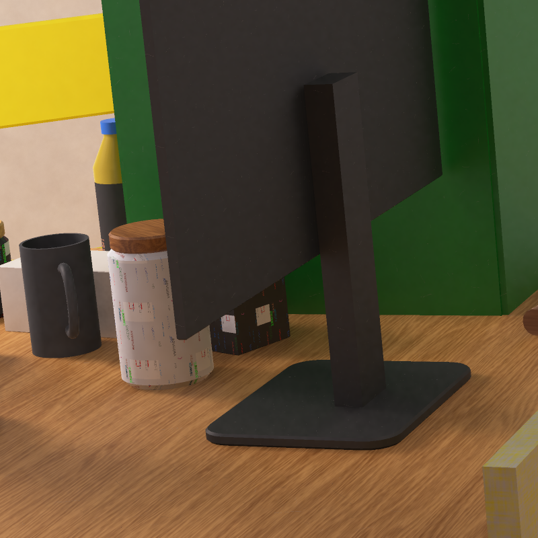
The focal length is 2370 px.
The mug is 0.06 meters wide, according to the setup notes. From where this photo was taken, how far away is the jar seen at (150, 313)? 1.88 meters
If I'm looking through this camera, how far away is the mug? 2.02 meters
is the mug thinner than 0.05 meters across nope
